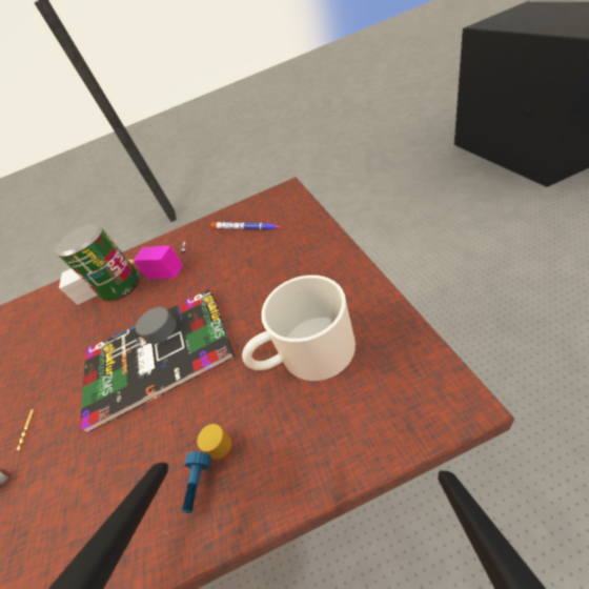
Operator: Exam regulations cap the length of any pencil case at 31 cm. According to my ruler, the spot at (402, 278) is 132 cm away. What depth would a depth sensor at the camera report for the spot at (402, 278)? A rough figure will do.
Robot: 132 cm
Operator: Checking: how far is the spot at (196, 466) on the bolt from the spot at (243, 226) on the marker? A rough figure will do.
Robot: approximately 40 cm
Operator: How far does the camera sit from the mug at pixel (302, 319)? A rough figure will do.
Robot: approximately 42 cm
